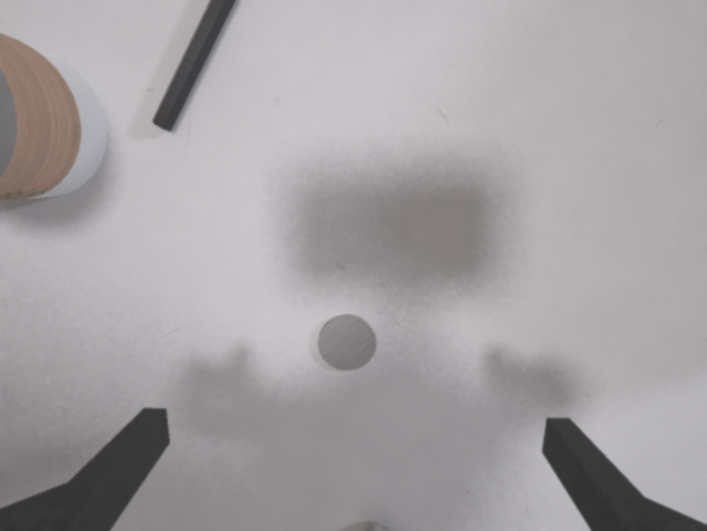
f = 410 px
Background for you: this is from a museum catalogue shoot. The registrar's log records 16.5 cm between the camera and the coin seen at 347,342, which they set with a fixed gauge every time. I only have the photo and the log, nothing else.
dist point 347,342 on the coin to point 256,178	7.2 cm
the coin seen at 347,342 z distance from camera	16.5 cm
